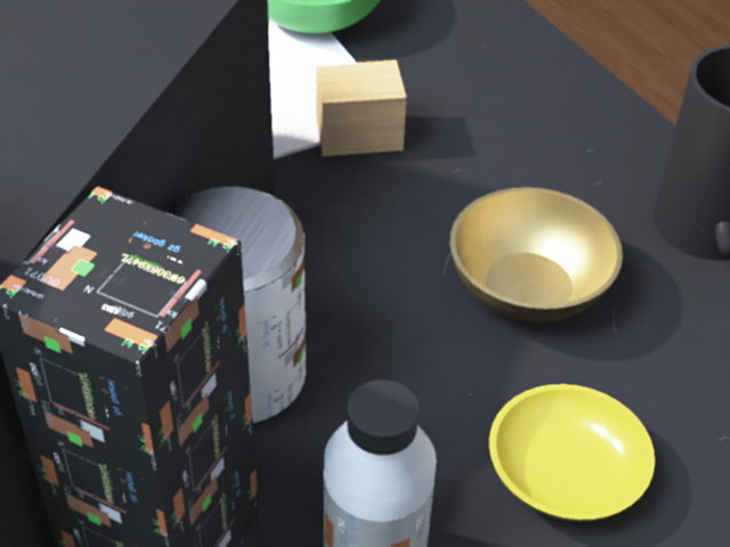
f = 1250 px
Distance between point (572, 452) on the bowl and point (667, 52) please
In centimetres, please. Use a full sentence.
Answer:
Measured point to point, point (572, 452) on the bowl and point (667, 52) are 176 centimeters apart.
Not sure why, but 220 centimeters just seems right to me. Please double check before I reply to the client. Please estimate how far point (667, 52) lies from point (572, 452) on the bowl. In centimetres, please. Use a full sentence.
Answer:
The segment joining point (572, 452) on the bowl and point (667, 52) has a length of 176 centimeters.
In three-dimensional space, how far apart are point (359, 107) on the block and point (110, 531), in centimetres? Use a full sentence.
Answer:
From point (359, 107) on the block to point (110, 531) it is 34 centimeters.
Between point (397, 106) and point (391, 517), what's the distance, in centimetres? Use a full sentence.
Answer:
Measured in 3D, the distance from point (397, 106) to point (391, 517) is 33 centimeters.
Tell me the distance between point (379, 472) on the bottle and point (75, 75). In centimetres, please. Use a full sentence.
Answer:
As the crow flies, point (379, 472) on the bottle to point (75, 75) is 24 centimeters.
